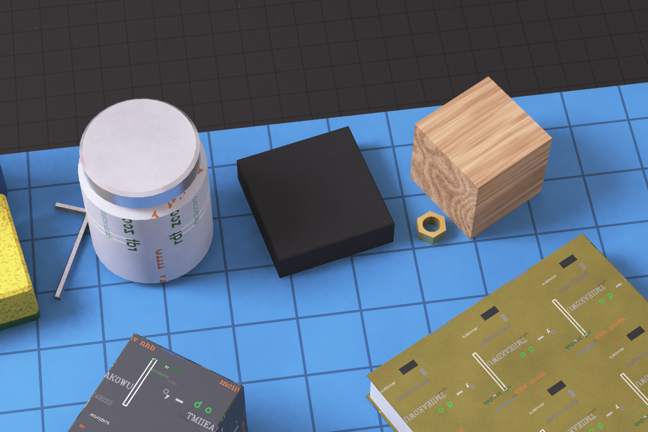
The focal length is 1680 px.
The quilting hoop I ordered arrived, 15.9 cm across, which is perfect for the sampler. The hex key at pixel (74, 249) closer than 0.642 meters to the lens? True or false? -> False
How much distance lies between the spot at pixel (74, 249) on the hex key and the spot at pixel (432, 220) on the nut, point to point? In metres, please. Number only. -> 0.21
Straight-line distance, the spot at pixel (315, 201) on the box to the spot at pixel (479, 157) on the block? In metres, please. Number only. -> 0.1
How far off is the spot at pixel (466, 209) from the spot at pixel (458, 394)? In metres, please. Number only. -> 0.119
